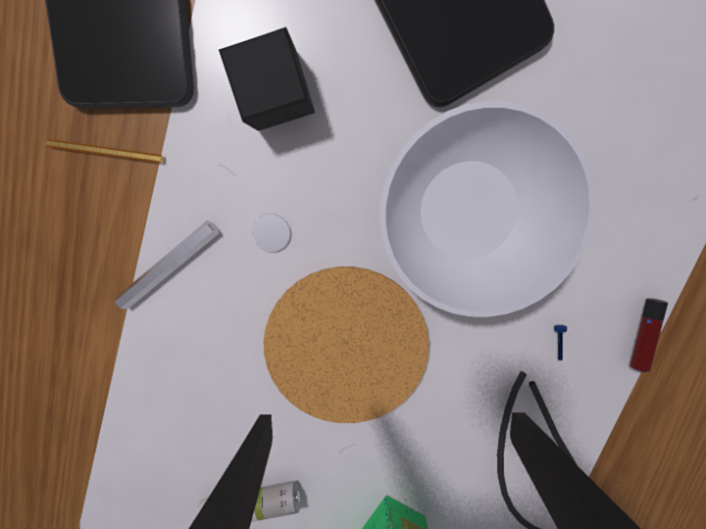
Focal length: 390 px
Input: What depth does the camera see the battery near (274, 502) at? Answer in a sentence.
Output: In camera coordinates, the battery near (274, 502) has a depth of 0.249 m.
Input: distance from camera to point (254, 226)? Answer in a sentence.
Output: The z-distance from the camera to point (254, 226) is 0.231 m.
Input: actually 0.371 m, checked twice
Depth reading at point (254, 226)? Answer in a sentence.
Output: The scene depth at point (254, 226) is 0.371 m.
